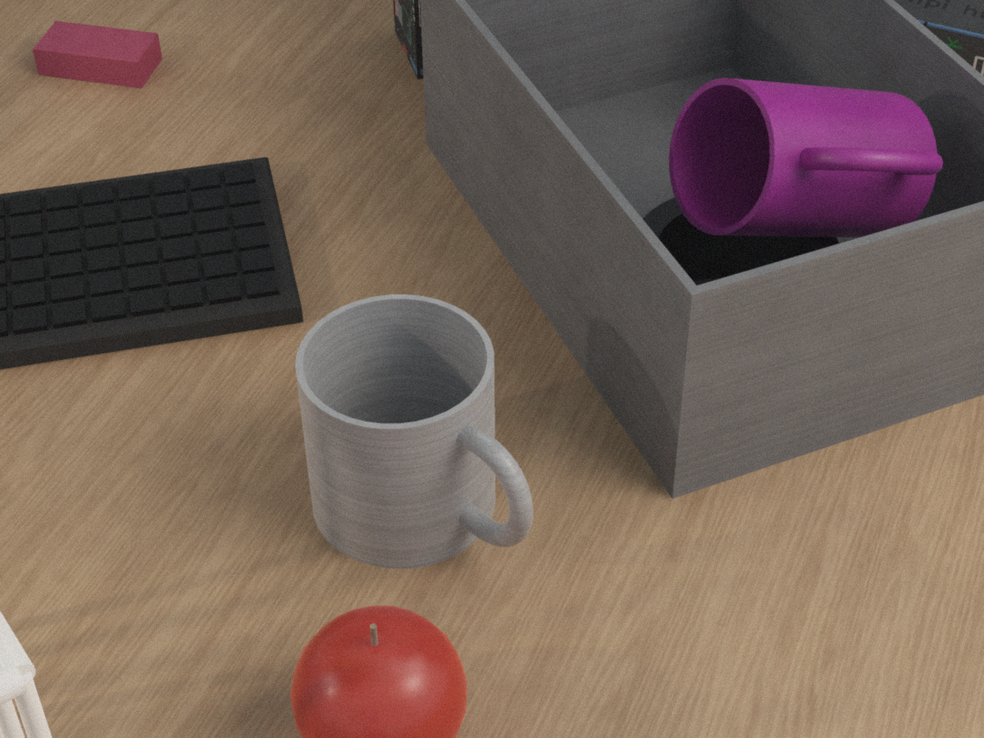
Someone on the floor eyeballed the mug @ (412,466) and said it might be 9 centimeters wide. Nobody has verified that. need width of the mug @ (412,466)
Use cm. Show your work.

Distance ≈ 69.2 cm
Opposite edges: (305, 453), (493, 409)
Span in the image = √((493 - 305)² + (453 - 409)²) = 193 px
Focal length ≈ 1660 px
Physical span = distance · span in the image / focal length = 69.2 · 193 / 1660 = 8.0 cm
